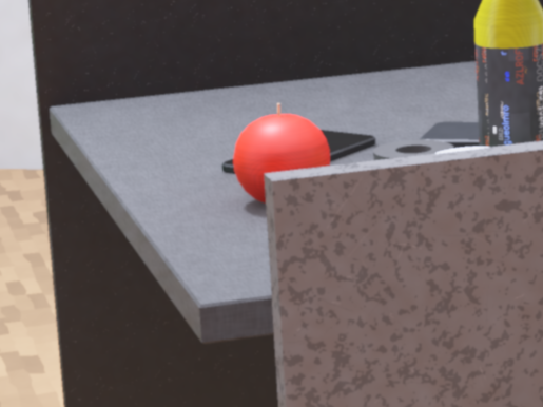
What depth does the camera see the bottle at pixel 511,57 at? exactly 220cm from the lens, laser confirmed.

Depth: 220cm.

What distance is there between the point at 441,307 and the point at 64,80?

127cm

